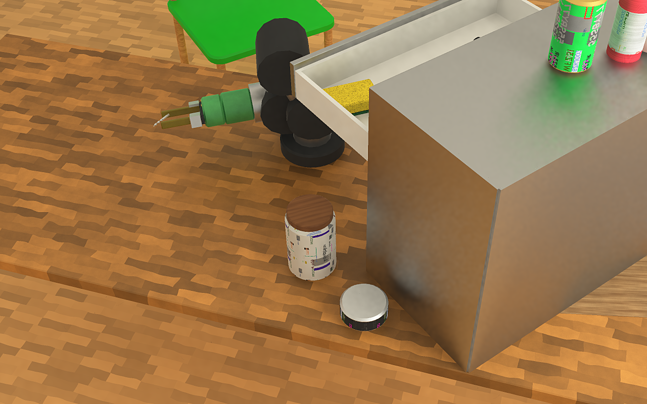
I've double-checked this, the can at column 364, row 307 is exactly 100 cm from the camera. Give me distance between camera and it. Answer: You said it's 100 cm.
